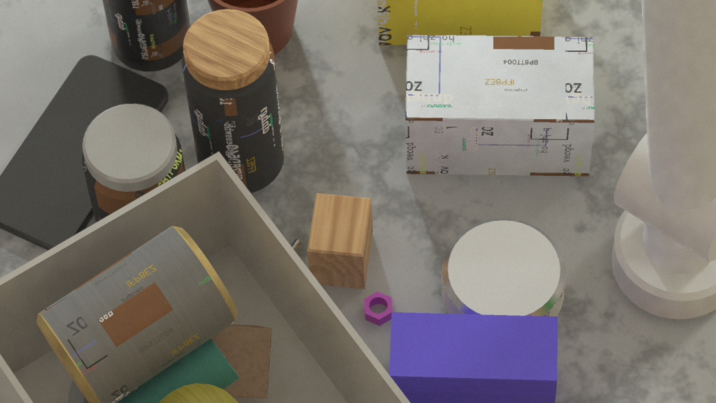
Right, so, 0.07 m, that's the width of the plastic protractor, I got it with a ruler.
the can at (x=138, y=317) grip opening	0.07 m.
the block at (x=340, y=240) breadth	0.04 m.
